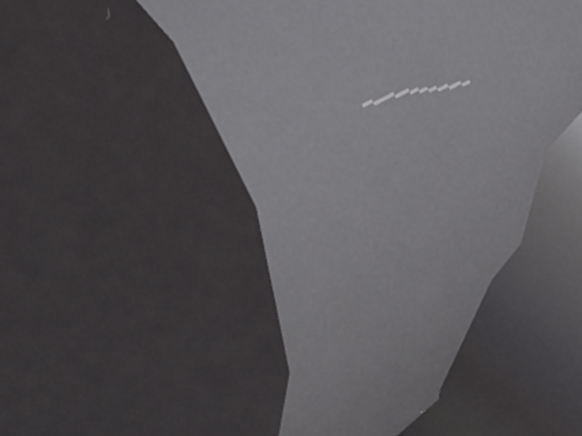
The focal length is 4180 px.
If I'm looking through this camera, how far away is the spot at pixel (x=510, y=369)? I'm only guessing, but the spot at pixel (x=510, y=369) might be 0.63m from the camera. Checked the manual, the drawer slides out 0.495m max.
0.472m
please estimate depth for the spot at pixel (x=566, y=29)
0.468m
